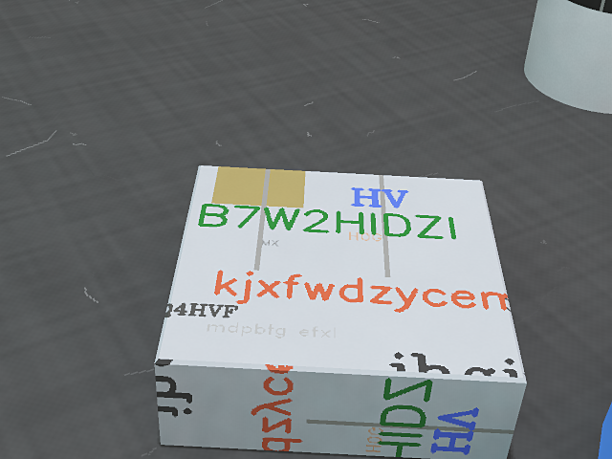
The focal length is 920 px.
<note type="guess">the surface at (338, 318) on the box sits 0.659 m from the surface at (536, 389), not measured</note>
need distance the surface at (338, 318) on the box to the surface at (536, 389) 0.061 m
